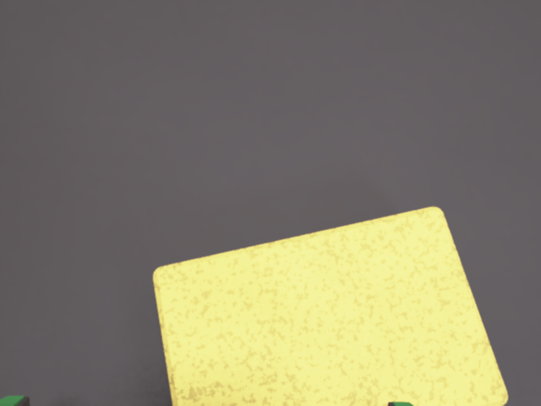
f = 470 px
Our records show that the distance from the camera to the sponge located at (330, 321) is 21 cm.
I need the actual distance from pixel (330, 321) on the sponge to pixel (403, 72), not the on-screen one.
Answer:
about 17.2 cm
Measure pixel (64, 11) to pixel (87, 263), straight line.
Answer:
about 16.9 cm
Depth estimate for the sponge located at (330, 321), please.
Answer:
21 cm
